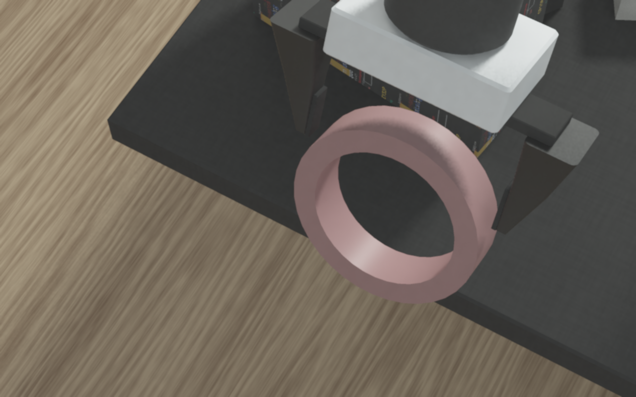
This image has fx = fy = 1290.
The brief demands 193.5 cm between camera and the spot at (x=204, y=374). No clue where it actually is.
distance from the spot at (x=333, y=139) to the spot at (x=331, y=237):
6.2 cm
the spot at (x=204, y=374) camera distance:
159 cm
